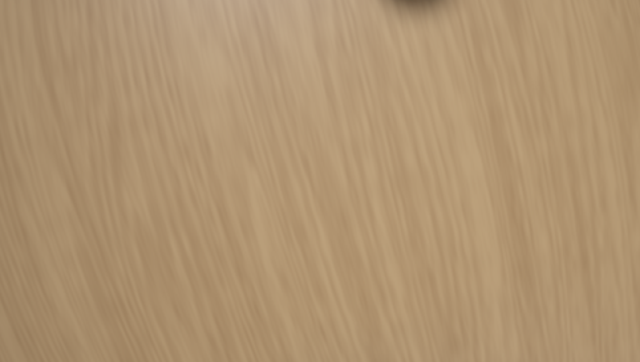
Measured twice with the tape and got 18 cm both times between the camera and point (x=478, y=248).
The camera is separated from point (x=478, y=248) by 18 cm.
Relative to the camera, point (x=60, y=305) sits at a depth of 17 cm.
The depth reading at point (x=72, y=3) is 16 cm.
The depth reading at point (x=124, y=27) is 16 cm.
